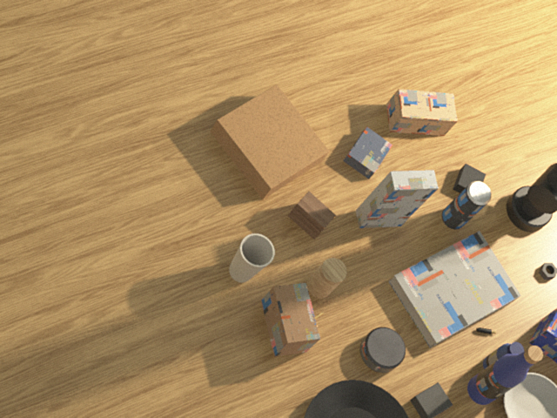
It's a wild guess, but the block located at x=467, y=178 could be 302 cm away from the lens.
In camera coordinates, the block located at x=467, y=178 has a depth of 303 cm.
